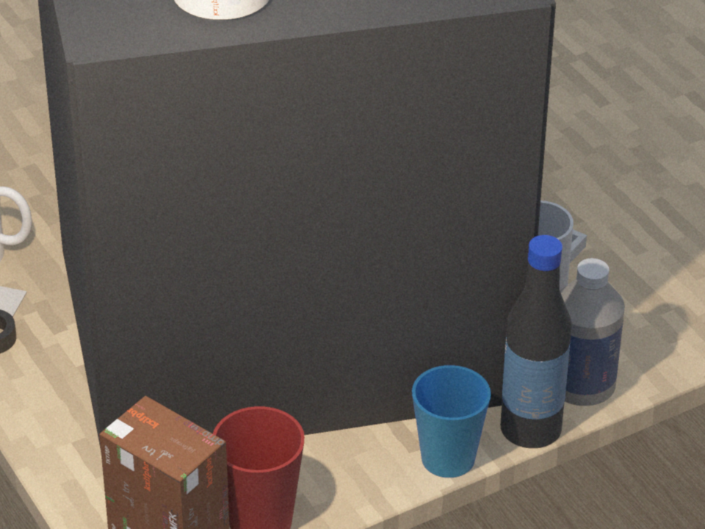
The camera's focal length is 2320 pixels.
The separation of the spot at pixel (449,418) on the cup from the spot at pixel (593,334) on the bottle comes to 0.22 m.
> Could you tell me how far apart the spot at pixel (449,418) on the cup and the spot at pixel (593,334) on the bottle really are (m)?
0.22 m.
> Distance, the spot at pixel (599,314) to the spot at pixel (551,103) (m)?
0.62 m.
